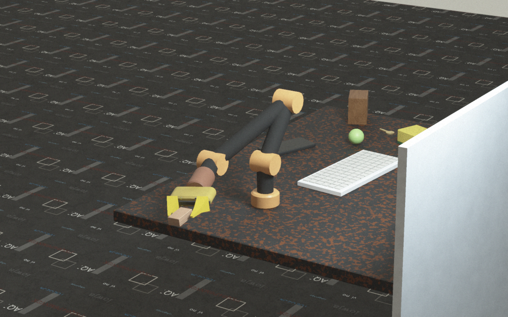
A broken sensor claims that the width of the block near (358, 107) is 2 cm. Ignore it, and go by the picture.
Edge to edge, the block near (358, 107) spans 5 cm.
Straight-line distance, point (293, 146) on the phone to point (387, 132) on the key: 30 cm.
